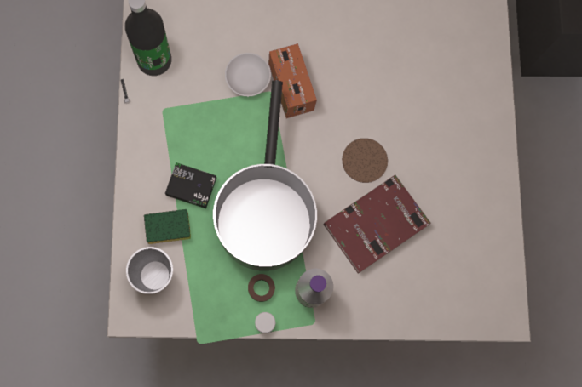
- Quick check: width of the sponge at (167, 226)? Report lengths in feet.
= 0.2
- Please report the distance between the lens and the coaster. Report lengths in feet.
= 5.7
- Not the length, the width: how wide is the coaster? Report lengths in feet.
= 0.3
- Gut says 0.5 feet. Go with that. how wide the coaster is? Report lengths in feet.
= 0.3
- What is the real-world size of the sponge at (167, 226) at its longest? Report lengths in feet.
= 0.3
